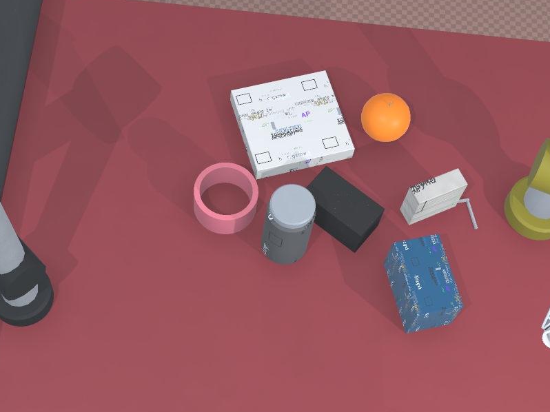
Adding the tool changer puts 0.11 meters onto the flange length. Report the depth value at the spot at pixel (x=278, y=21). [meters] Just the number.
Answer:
1.61
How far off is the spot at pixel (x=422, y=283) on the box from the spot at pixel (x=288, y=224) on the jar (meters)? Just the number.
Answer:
0.2
